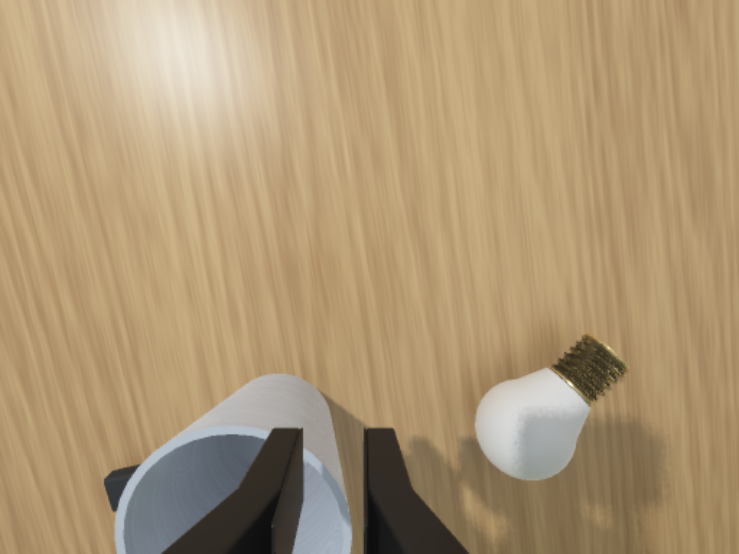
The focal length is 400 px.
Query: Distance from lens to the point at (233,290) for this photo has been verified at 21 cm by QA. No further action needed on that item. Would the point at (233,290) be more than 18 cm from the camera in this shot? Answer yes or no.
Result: yes
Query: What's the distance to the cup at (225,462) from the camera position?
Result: about 20 cm
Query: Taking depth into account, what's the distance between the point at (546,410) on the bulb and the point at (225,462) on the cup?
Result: about 16 cm
